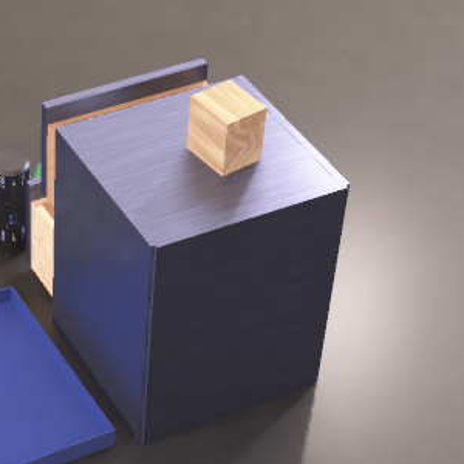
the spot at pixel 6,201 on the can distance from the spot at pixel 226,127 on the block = 0.4 m
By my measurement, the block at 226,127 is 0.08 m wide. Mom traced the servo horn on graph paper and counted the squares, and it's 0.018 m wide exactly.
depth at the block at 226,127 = 1.75 m
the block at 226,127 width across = 0.08 m
